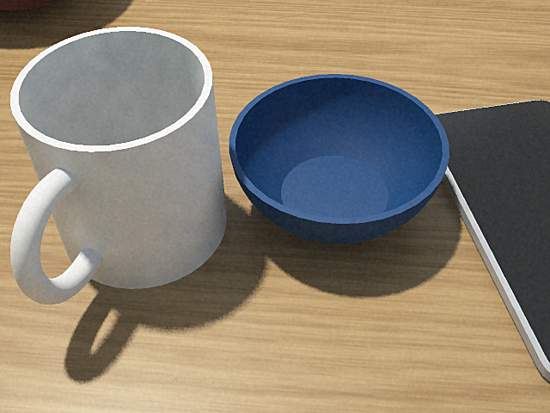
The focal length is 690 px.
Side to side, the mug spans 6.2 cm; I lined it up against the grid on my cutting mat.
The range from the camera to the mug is 21.5 cm.
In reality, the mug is 6.2 cm wide.
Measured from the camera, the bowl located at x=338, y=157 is 29.4 cm away.
